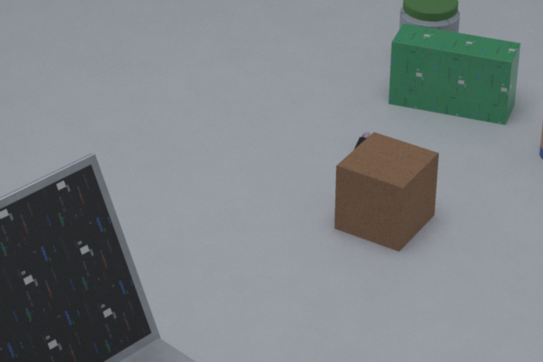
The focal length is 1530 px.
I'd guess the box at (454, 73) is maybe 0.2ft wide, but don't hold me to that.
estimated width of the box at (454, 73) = 0.4ft
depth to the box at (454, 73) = 6.8ft
